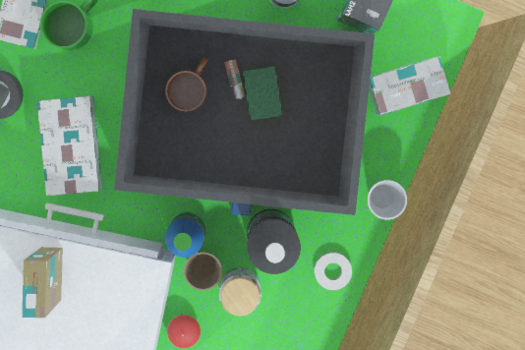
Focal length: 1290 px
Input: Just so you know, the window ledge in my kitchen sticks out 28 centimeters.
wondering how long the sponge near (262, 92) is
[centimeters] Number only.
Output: 9
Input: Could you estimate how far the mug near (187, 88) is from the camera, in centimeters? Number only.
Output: 234
